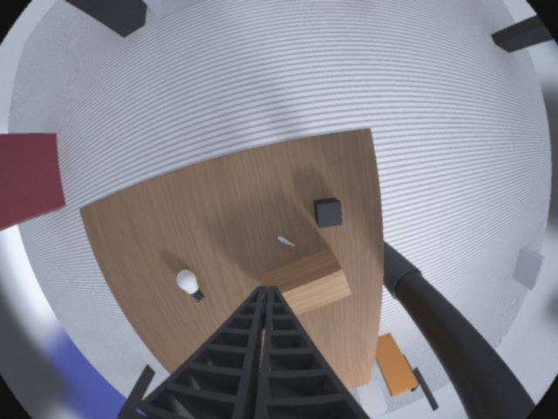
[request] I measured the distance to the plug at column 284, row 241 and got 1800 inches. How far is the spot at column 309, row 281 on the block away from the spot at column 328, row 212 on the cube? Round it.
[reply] 4 inches
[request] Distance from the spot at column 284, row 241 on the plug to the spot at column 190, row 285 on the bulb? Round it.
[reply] 8 inches
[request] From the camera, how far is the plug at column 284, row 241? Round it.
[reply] 1800 inches can't be right. It looks like about 14 inches.
